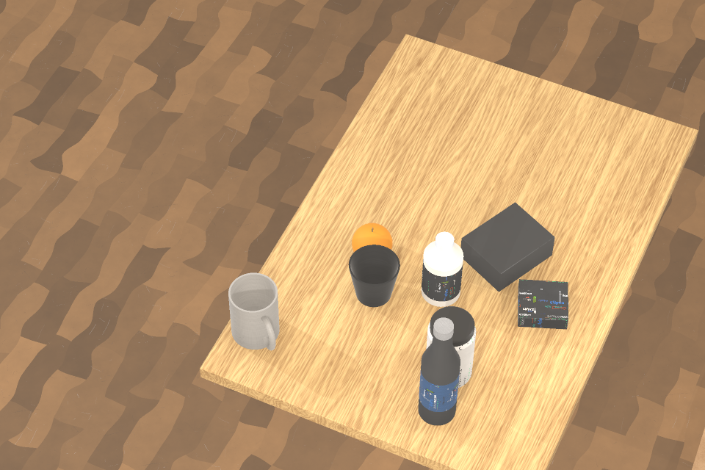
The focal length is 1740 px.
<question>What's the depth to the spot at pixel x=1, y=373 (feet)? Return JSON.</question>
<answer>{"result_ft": 11.7}</answer>
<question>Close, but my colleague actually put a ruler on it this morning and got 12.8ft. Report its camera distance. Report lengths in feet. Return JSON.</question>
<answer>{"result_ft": 12.8}</answer>
